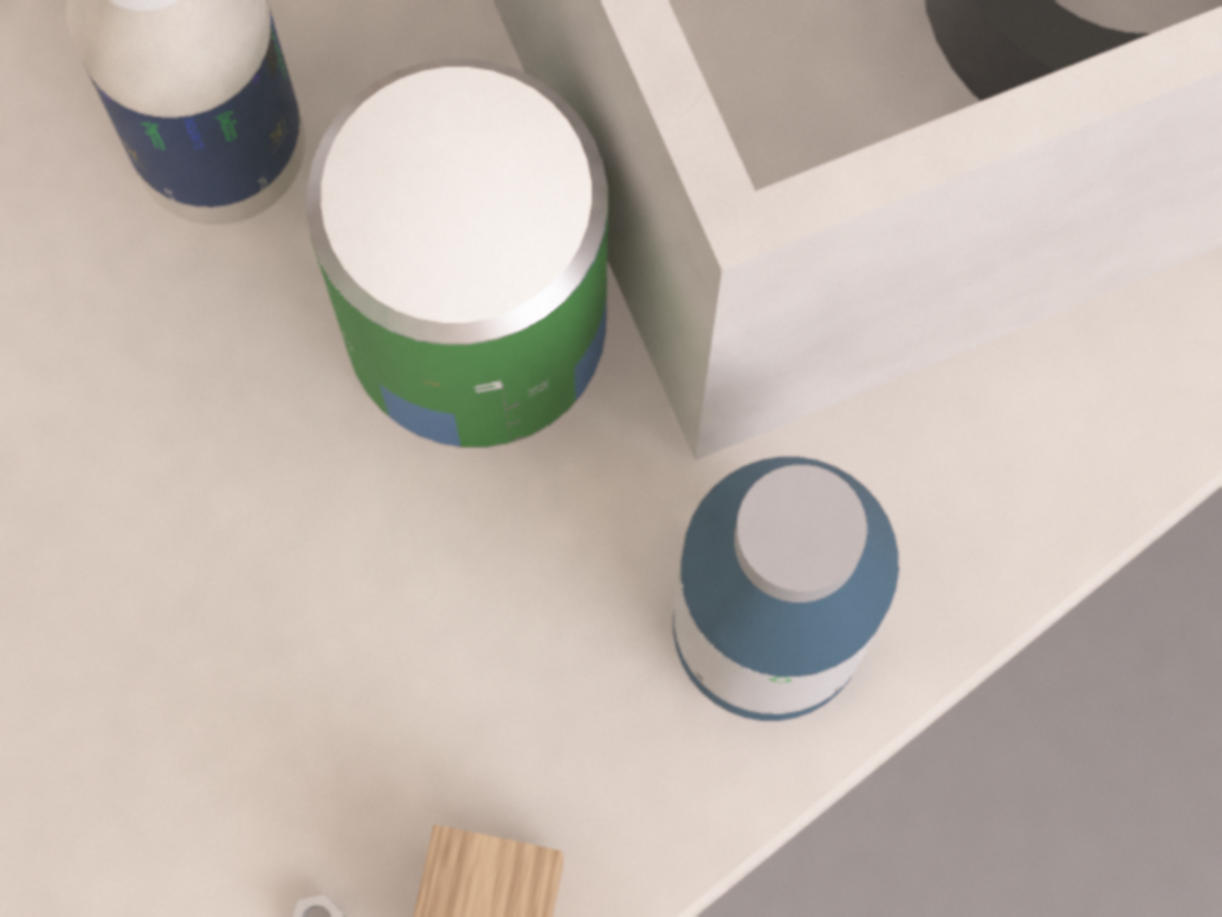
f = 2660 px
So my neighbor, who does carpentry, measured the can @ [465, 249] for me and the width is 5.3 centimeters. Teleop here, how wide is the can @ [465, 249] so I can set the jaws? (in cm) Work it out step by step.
True span = 5.3 cm (as stated)
Answer: 5.3 cm
